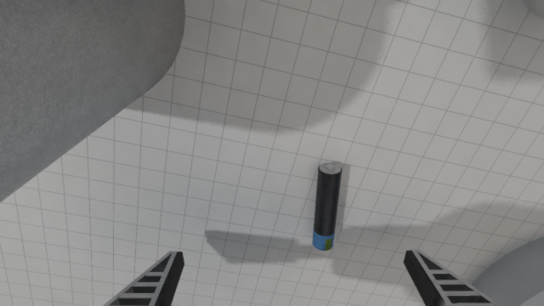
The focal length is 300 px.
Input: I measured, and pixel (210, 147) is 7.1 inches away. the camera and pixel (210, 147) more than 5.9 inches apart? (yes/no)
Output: Yes.
